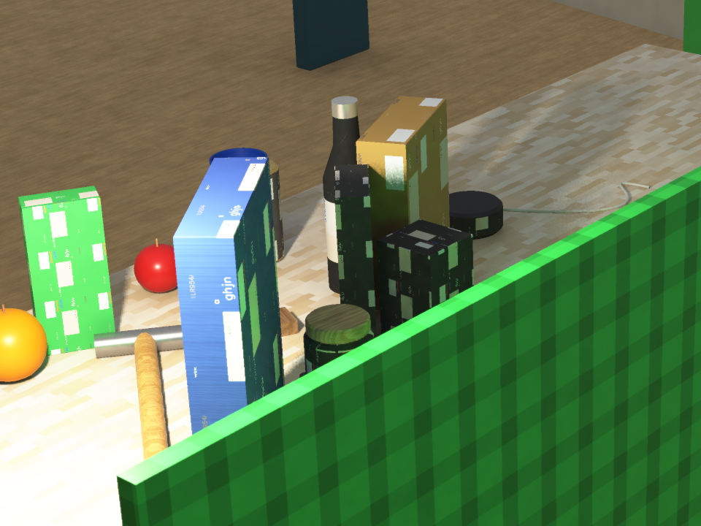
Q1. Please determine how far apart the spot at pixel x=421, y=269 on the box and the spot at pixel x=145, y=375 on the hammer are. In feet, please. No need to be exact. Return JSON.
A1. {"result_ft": 1}

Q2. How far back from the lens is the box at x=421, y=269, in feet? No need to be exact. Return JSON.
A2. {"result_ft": 6}

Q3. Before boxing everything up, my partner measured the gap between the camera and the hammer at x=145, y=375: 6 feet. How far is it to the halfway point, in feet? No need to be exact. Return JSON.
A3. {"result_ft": 3}

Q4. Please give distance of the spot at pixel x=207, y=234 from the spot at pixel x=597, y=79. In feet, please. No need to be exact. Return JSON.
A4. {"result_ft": 4}

